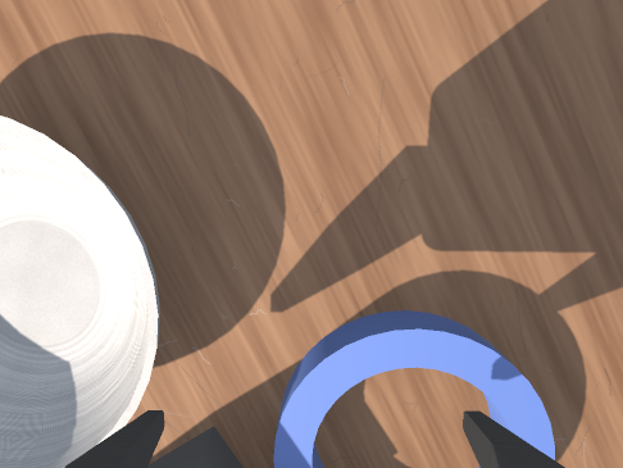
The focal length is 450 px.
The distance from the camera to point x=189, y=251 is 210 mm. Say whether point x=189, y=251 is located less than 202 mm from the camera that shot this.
No.
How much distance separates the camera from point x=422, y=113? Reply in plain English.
The camera sees point x=422, y=113 at a depth of 201 mm.
